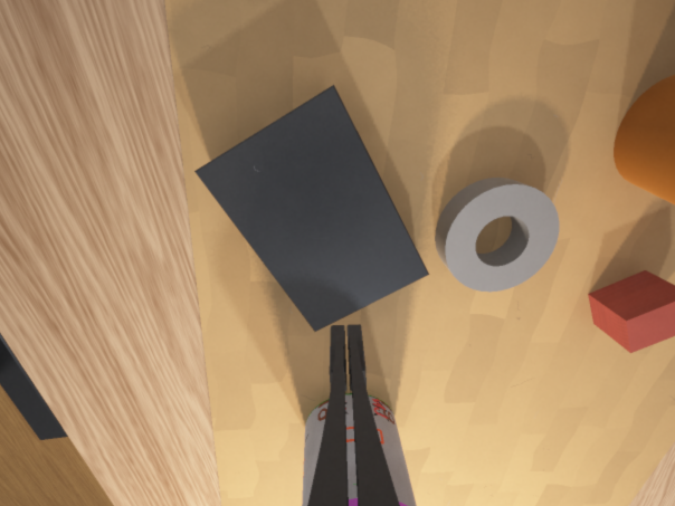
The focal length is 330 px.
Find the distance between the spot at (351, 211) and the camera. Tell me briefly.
Approximately 17.2 centimetres.
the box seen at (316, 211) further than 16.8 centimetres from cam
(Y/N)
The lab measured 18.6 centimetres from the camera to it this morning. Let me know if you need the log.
Y
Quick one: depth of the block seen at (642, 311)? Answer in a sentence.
The camera is 22.4 centimetres from the block seen at (642, 311).
